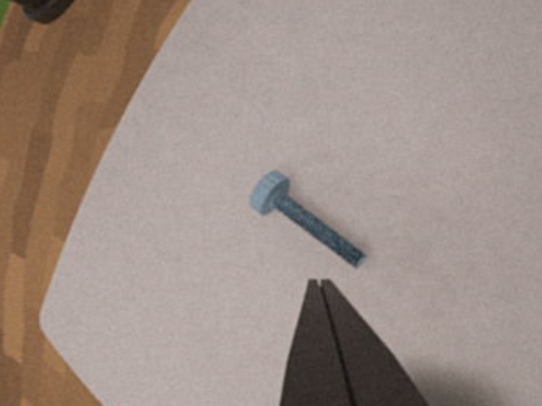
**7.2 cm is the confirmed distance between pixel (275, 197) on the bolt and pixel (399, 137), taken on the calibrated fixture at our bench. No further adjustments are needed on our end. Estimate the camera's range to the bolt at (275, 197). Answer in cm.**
20.2

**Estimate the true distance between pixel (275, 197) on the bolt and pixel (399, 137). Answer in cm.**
7.2

